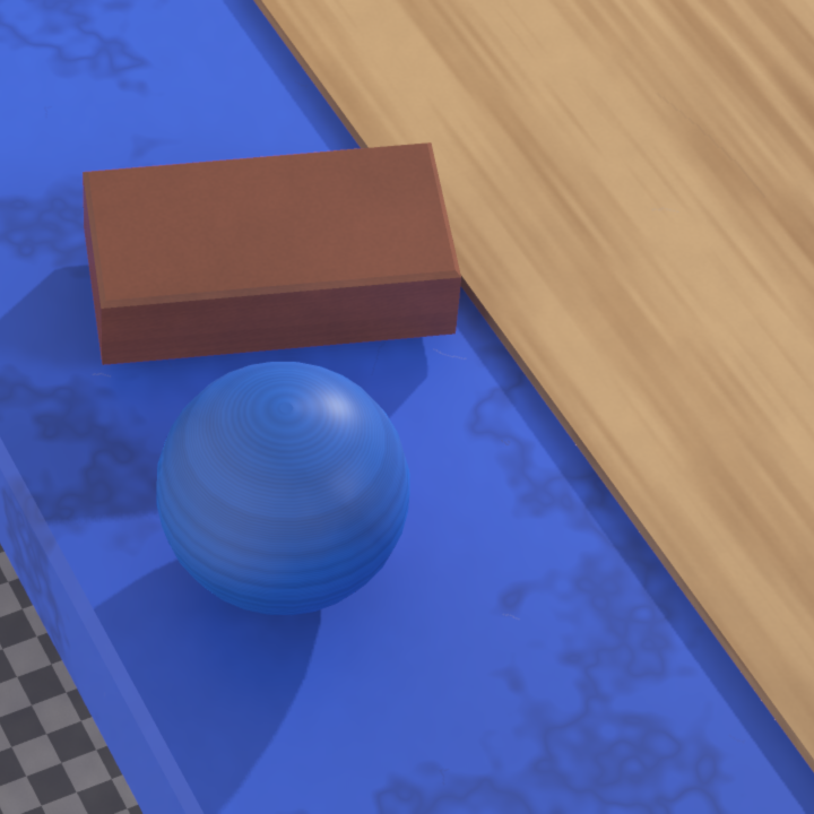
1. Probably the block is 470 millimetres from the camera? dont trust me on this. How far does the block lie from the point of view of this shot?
578 millimetres
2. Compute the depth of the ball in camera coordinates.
527 millimetres
